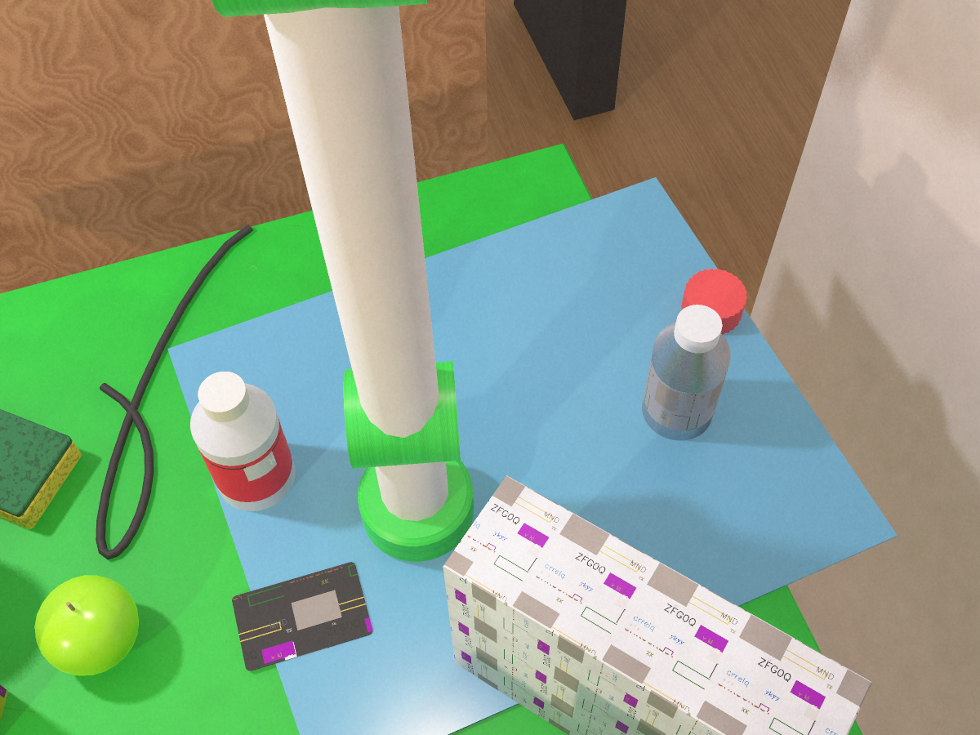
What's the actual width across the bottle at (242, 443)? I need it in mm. About 54 mm.
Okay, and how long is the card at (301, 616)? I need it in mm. About 86 mm.
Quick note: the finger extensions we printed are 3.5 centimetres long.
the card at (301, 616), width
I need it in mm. About 52 mm.
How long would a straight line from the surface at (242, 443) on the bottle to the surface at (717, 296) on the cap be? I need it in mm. About 376 mm.
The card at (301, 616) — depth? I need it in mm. About 774 mm.
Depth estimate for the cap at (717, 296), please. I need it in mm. About 881 mm.
